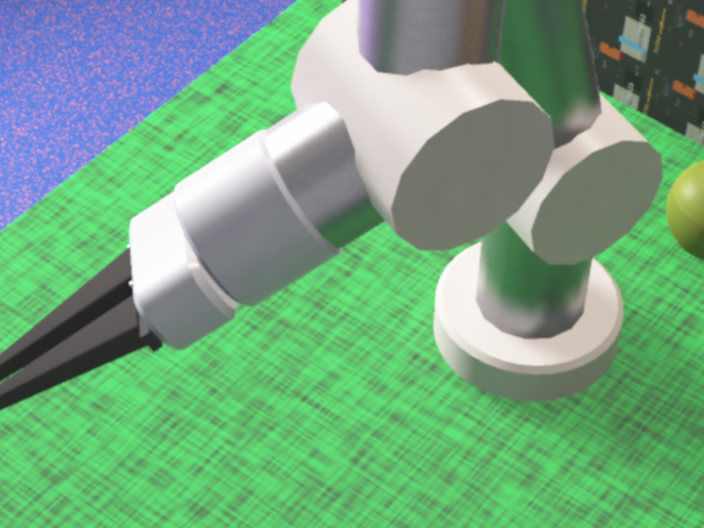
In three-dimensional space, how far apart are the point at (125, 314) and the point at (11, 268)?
33.5 cm
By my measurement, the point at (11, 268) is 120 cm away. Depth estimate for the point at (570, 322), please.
112 cm
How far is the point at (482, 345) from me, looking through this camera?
111.5 cm
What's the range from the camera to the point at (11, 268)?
120 cm
